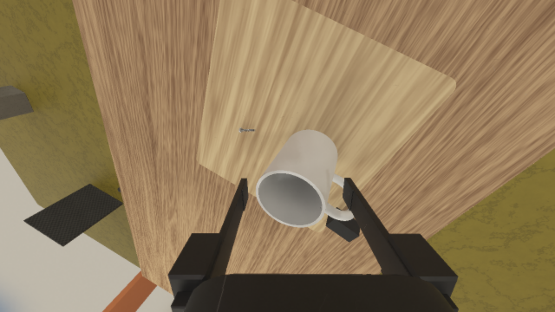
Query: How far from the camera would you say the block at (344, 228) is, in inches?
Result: 11.2
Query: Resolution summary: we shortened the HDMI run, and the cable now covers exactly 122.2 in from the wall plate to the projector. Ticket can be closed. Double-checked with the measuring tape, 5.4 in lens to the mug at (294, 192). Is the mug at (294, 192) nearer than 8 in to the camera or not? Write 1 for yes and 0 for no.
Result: 1
